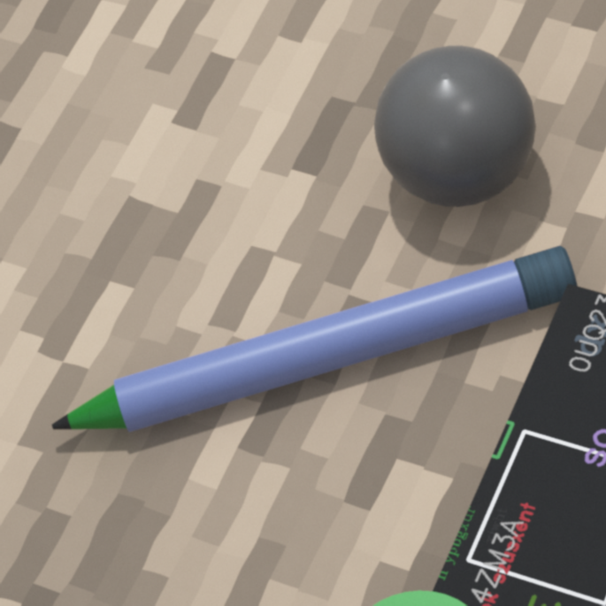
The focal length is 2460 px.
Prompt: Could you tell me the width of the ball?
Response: 0.044 m

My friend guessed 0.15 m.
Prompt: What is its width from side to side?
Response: 0.044 m

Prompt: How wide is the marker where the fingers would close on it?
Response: 0.015 m

